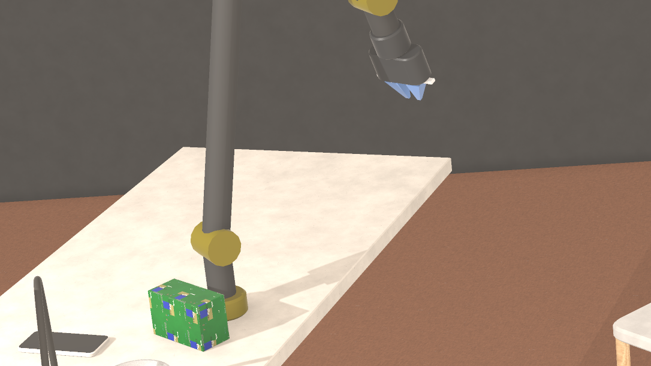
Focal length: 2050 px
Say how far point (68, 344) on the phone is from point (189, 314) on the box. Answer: 0.22 metres
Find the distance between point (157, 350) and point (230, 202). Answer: 0.27 metres
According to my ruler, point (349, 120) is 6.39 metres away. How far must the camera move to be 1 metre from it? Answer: 5.39 metres
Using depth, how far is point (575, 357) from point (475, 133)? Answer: 1.38 metres
